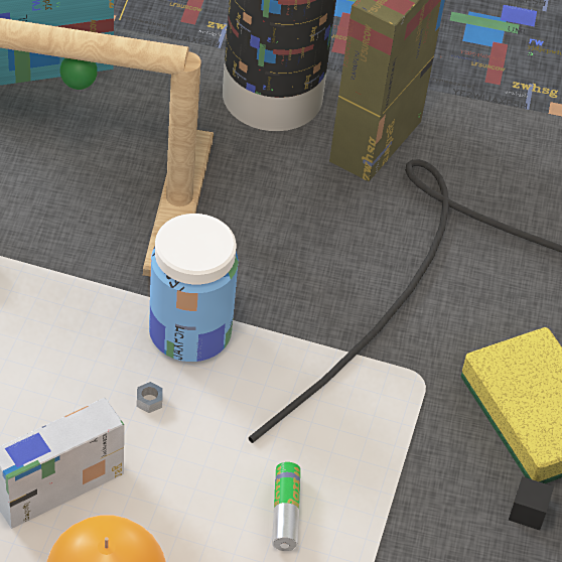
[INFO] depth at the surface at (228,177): 5ft
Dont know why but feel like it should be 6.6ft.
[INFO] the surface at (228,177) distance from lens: 5ft
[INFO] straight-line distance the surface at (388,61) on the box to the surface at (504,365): 0.8ft
